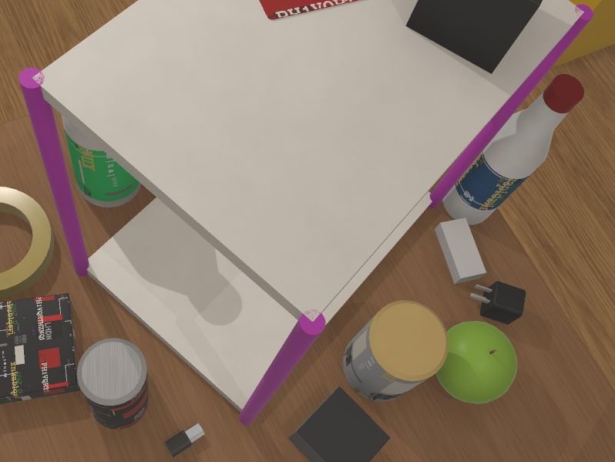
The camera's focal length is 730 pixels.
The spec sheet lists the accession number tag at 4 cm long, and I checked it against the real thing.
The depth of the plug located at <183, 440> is 67 cm.
